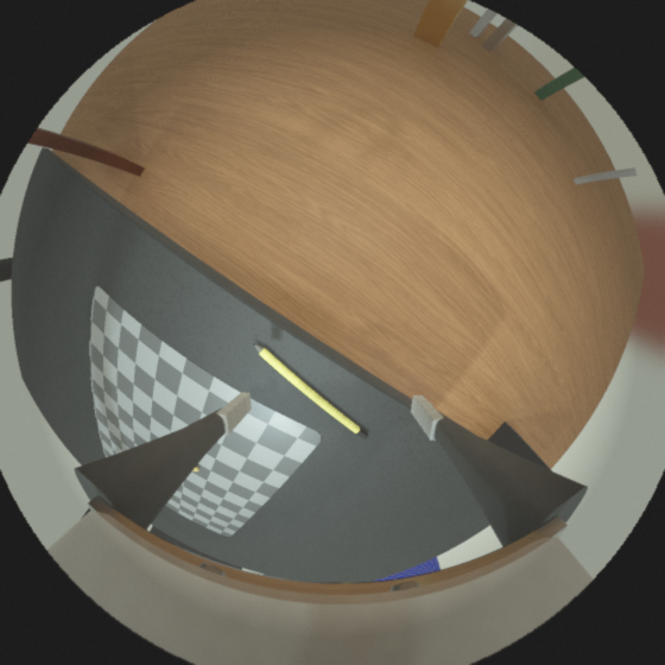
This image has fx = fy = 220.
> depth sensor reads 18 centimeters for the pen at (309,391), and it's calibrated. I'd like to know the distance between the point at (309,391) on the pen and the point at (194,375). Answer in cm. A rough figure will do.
11 centimeters.
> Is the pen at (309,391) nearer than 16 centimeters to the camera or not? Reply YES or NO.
NO.
